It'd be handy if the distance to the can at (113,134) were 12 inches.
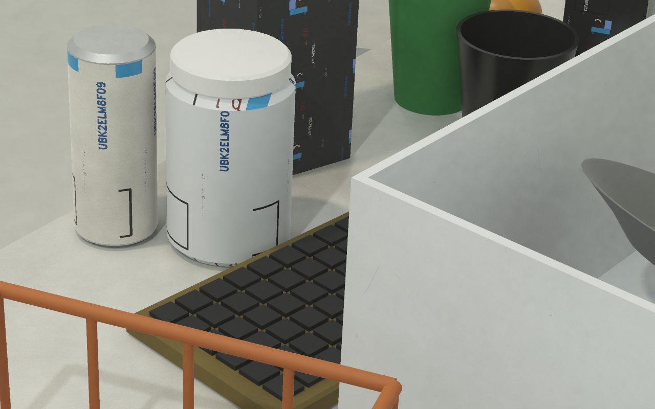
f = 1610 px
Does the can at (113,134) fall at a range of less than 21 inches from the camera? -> No.
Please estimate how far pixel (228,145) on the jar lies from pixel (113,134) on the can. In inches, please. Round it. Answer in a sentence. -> The vector from pixel (228,145) on the jar to pixel (113,134) on the can has a length of 3 inches.
